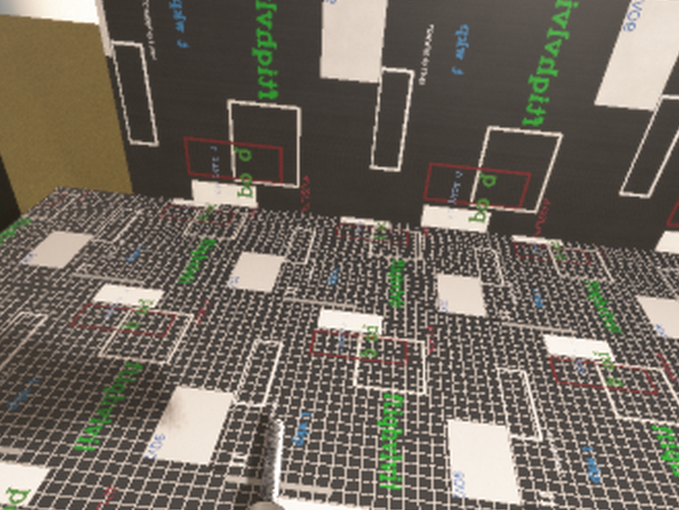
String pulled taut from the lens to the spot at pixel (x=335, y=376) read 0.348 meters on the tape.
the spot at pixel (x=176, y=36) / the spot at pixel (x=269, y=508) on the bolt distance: 0.589 meters
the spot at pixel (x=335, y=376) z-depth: 0.348 meters
